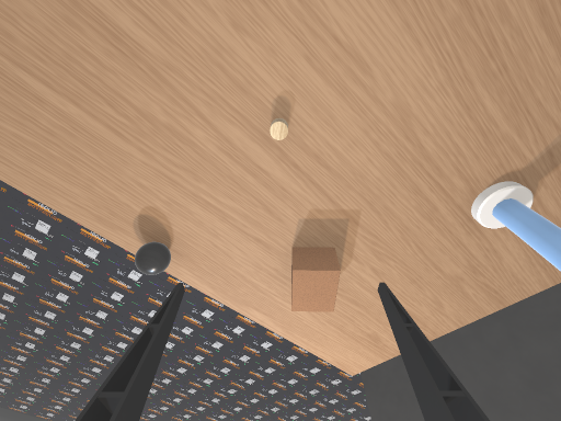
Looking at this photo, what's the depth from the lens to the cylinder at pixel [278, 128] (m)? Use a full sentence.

The cylinder at pixel [278, 128] sits 0.378m from the camera.

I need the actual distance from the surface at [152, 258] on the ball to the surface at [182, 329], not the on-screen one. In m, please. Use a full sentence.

The Euclidean distance from the surface at [152, 258] on the ball to the surface at [182, 329] measures 1.822m.

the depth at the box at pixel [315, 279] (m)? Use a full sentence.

The camera is separated from the box at pixel [315, 279] by 0.483m.

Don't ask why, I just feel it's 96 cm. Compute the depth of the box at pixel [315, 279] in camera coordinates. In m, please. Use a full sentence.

The range from the camera to the box at pixel [315, 279] is 0.483m.

